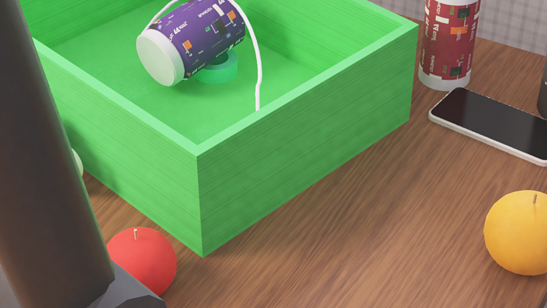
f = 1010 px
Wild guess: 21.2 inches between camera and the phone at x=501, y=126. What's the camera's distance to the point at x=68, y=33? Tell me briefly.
Roughly 47.6 inches.
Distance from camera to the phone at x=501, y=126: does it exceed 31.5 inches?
Yes.
